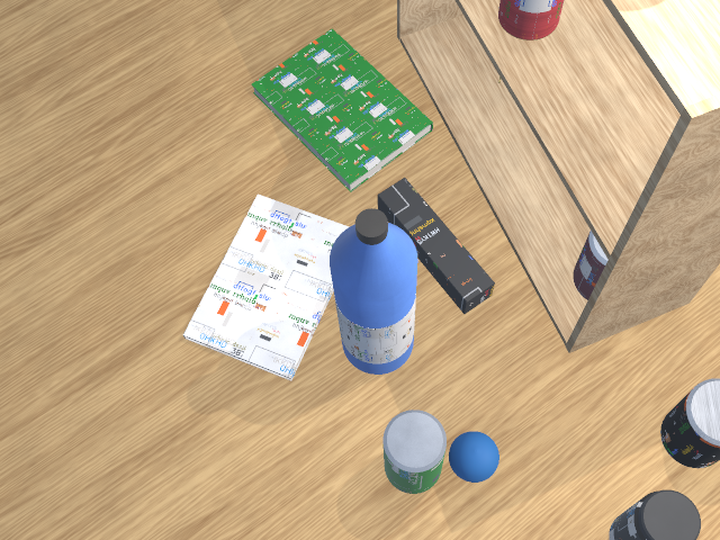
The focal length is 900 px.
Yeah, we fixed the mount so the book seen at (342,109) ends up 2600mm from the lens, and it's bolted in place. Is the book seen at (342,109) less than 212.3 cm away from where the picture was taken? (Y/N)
N
